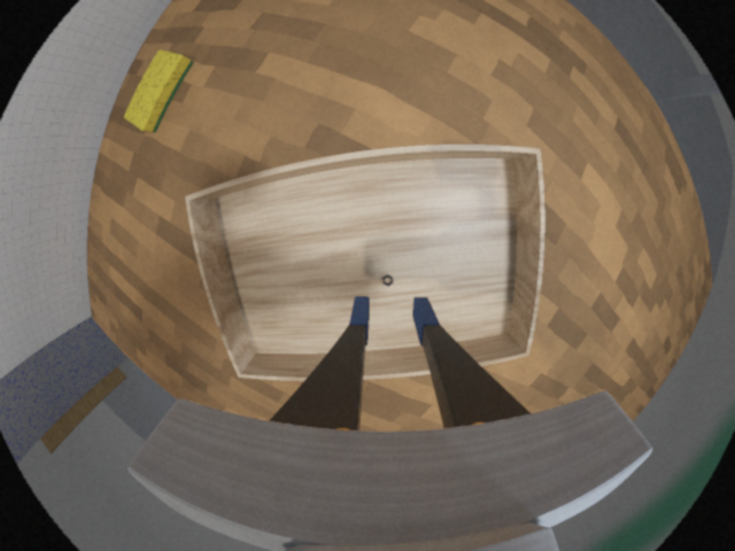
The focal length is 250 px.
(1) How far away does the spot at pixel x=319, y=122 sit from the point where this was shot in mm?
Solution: 195mm
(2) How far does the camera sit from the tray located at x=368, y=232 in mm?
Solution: 222mm
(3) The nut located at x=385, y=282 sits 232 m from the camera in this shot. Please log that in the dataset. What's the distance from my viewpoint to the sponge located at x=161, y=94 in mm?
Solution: 161mm
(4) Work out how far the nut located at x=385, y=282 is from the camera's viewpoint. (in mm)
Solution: It looks closer to 232mm, so I'd double-check that 232 m.
